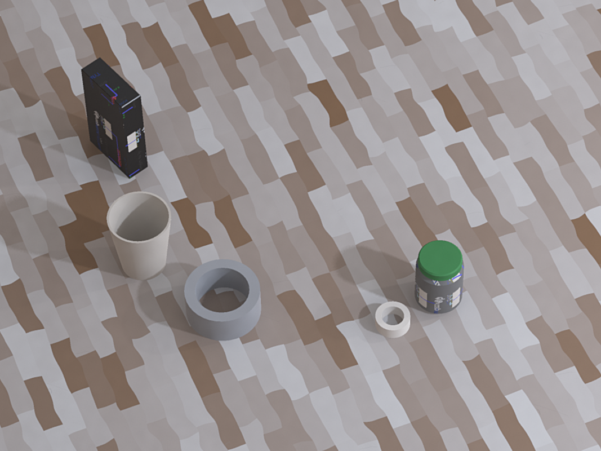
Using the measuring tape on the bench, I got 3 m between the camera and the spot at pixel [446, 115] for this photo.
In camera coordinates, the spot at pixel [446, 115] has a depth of 3 m.
